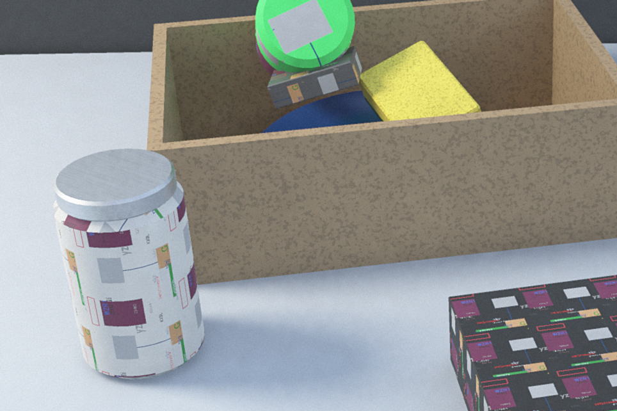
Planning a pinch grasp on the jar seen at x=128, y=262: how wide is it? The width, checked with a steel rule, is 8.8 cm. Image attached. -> 8.8 cm.
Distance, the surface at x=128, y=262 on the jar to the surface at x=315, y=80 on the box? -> 29.3 cm.
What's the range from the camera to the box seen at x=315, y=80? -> 111.7 cm.
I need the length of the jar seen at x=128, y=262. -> 16.5 cm.
